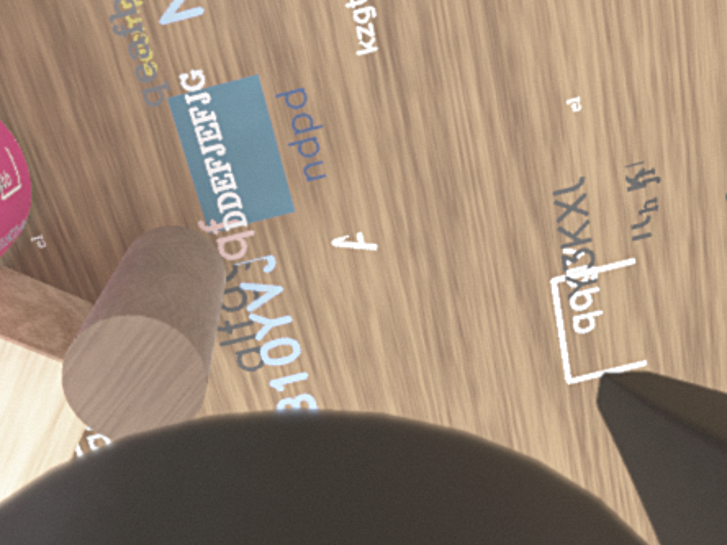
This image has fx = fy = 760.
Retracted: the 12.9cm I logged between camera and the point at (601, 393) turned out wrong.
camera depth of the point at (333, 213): 27.6cm.
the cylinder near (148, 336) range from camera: 19.6cm.
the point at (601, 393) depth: 12.1cm.
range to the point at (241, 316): 28.5cm.
